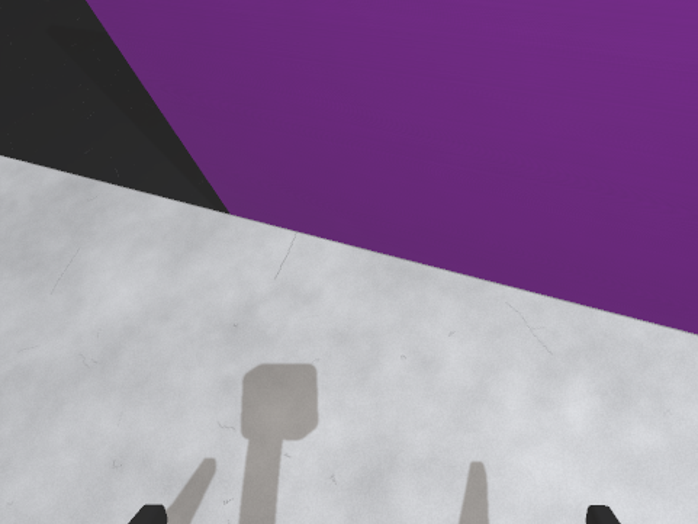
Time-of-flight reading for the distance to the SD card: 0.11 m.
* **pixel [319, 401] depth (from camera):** 0.23 m
